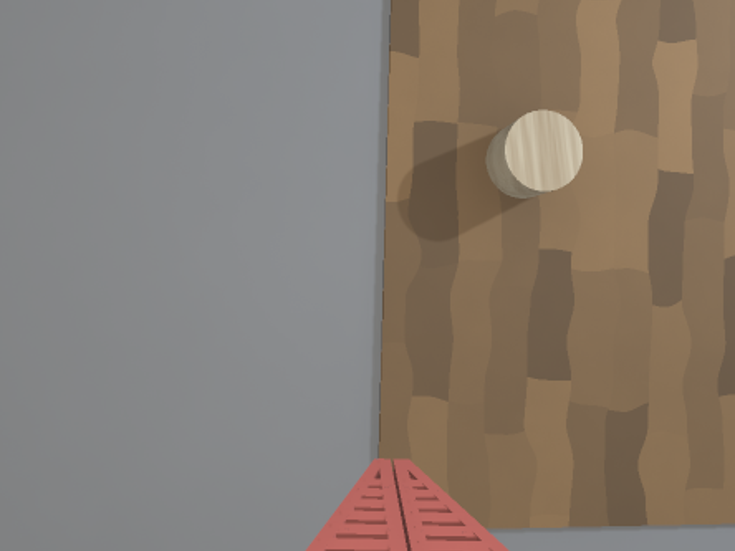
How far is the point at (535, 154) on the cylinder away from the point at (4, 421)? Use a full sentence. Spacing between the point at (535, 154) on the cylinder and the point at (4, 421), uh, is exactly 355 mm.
Taking depth into account, the point at (535, 154) on the cylinder and the point at (4, 421) are 355 mm apart.
